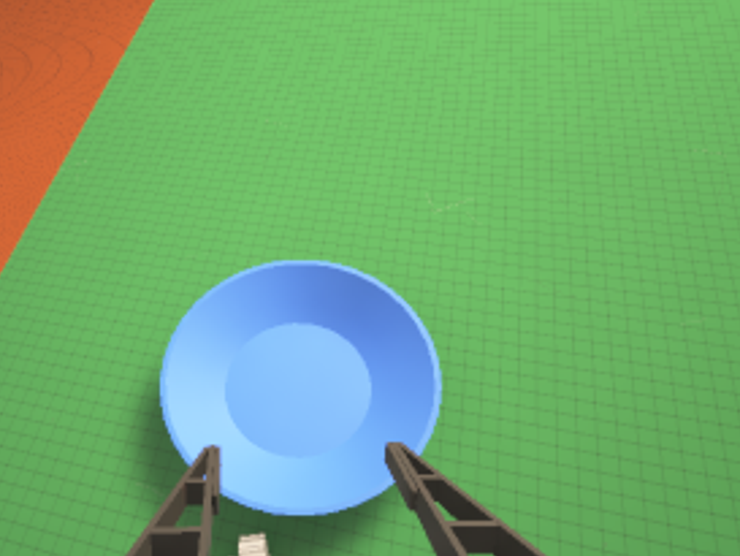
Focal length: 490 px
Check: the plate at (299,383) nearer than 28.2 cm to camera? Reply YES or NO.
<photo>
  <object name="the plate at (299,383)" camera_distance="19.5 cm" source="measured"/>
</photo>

YES.

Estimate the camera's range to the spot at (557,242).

Depth: 25.2 cm.

